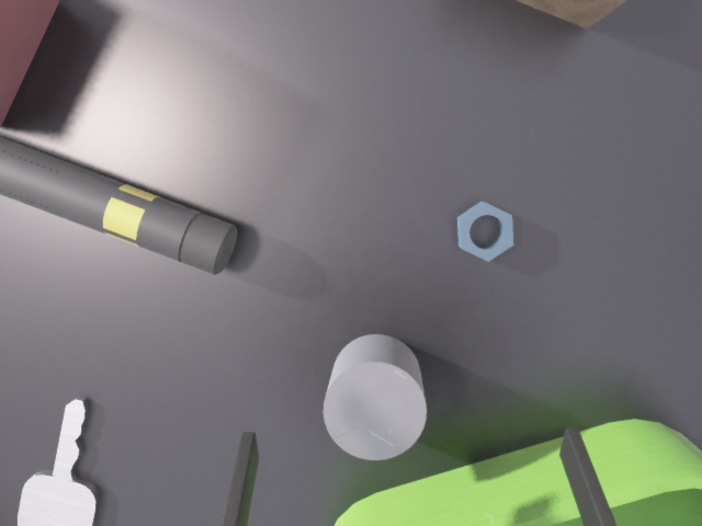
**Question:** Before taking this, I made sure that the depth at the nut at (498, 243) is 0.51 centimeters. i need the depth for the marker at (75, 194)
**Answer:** 18 centimeters

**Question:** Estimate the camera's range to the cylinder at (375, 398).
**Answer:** 17 centimeters

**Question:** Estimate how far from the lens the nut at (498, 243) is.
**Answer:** That 0.51 centimeters doesn't fit this picture. I'd estimate 18.4 centimeters.

